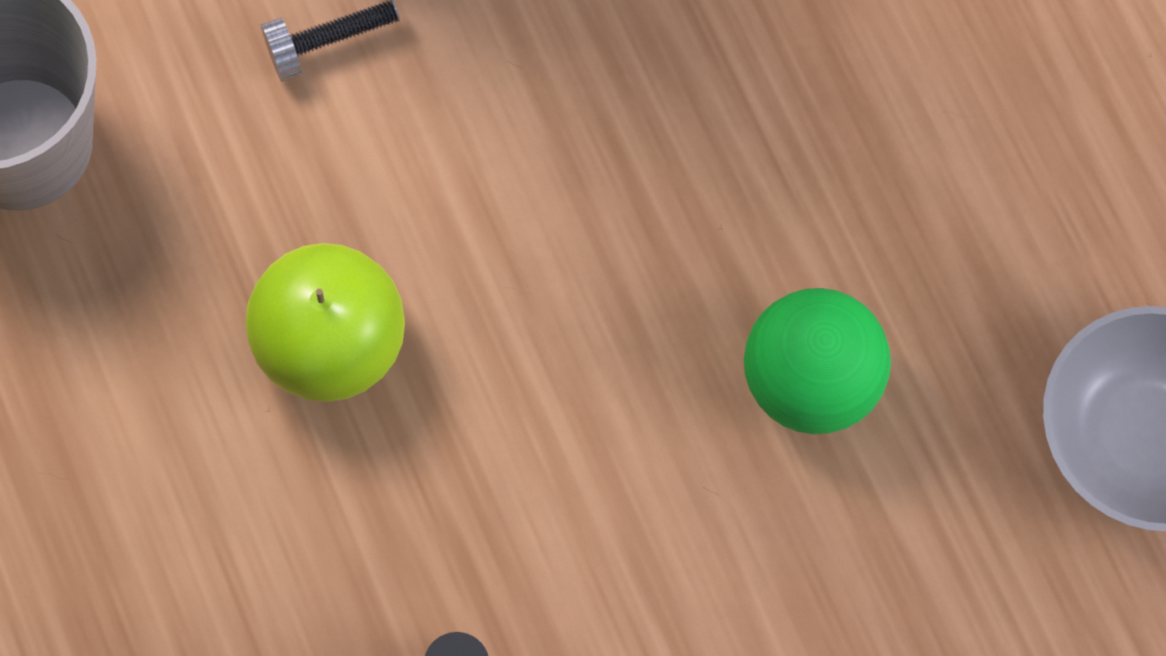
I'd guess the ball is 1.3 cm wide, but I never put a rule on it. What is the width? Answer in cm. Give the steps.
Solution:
Depth ~ 100.4 cm
Opposite edges: (748, 384), (886, 338)
Span in pixels = sqrt((886 - 748)**2 + (384 - 338)**2) = 145 px
Focal length ~ 2680 px
Actual span = depth * span in pixels / focal length = 100.4 * 145 / 2680 = 5.4 cm
